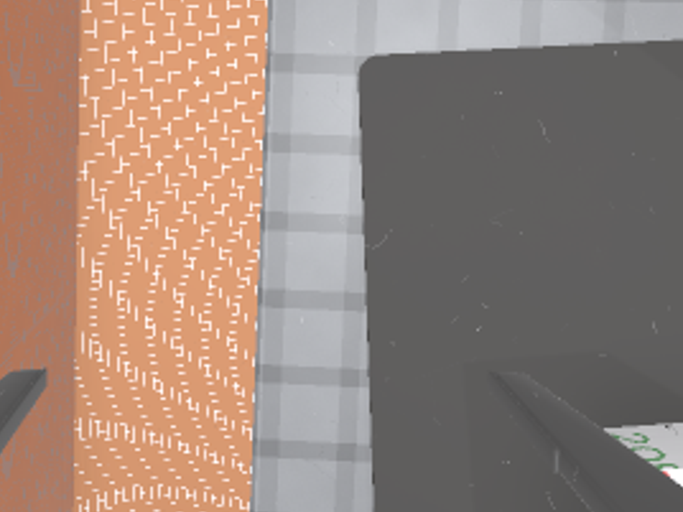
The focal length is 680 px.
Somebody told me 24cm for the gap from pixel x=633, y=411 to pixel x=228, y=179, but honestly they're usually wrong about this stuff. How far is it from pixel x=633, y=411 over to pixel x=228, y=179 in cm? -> 92.3cm
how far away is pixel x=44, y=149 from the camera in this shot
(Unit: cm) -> 94.8cm
